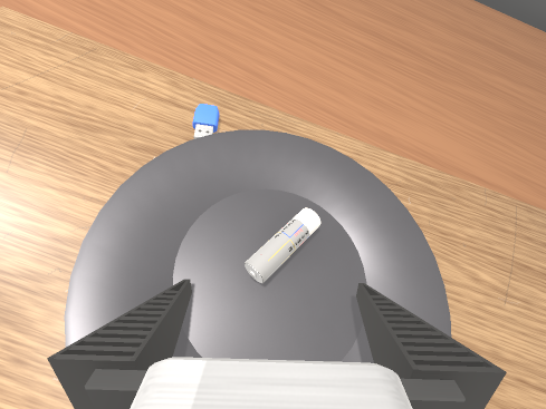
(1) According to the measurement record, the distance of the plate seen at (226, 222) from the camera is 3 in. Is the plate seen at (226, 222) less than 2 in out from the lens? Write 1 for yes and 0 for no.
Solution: 0
